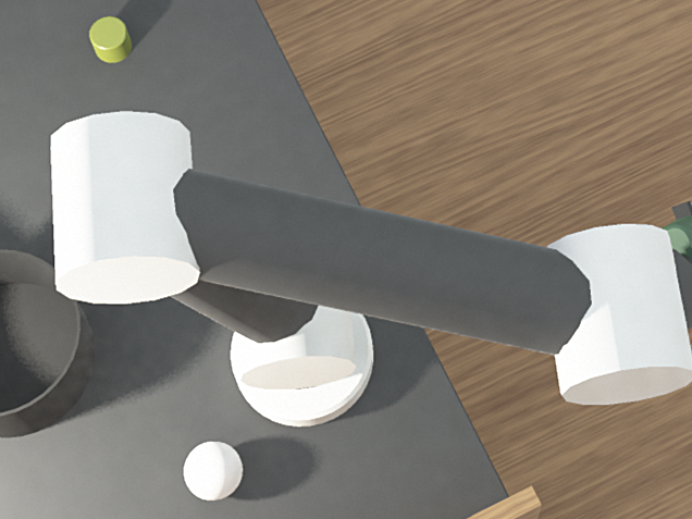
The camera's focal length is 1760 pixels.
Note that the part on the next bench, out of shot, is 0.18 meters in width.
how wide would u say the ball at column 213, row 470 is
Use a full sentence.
The width of the ball at column 213, row 470 is 0.06 meters.

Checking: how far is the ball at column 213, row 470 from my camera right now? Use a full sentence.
The ball at column 213, row 470 sits 1.7 meters from the camera.

